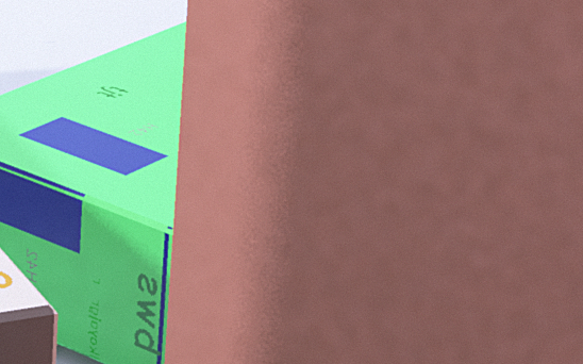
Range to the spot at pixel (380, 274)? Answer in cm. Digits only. 21.5
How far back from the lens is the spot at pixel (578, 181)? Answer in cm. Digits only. 19.7
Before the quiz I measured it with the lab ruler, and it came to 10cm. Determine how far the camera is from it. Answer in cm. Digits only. 10
